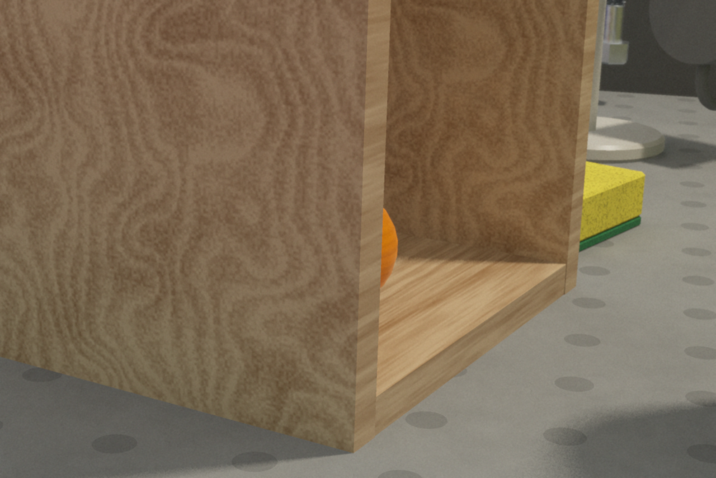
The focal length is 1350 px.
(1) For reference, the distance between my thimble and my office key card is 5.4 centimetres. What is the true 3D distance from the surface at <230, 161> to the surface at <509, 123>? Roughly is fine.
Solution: About 24 centimetres.
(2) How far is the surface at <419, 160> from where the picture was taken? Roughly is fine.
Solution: About 78 centimetres.
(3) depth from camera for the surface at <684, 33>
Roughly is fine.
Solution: About 103 centimetres.
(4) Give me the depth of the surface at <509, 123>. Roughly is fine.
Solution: About 74 centimetres.
